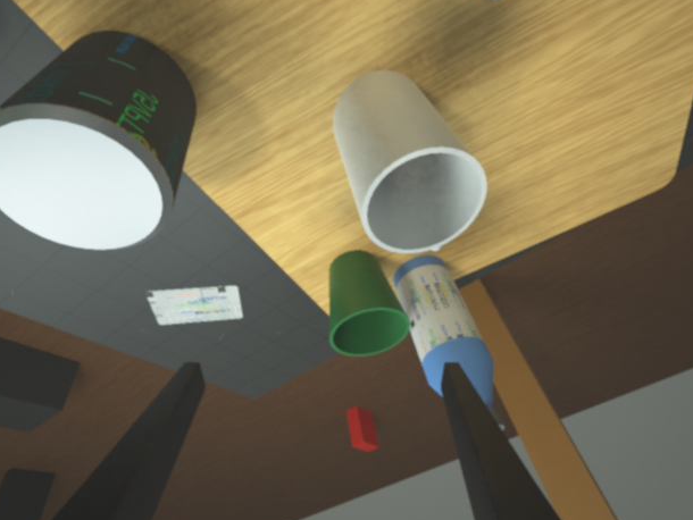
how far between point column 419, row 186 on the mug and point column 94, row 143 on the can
roughly 19 cm
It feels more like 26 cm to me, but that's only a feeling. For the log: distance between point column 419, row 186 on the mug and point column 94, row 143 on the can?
roughly 19 cm
